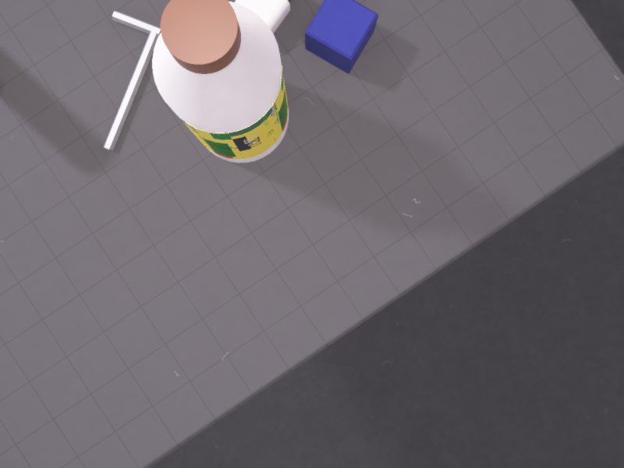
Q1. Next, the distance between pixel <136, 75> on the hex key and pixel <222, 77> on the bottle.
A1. Around 0.151 meters.

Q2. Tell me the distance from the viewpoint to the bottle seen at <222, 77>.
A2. Depth: 0.28 meters.

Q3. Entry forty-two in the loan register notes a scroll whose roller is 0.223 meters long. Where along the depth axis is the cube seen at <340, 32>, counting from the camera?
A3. Somewhere near 0.385 meters.

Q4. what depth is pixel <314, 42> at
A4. About 0.393 meters from the camera.

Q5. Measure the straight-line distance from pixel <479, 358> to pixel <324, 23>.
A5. I'd say 0.855 meters.

